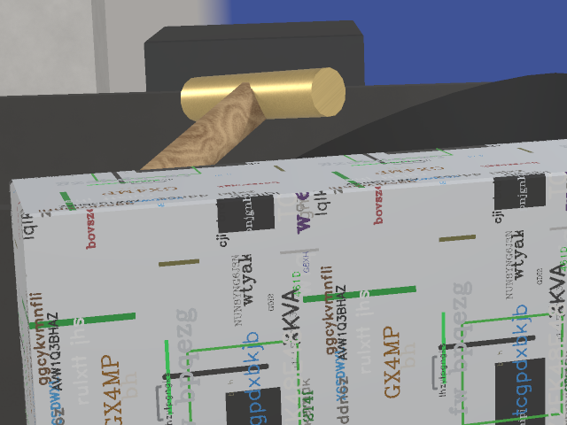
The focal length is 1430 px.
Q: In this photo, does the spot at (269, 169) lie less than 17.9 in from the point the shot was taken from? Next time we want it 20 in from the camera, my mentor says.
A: yes
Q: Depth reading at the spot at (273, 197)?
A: 14 in
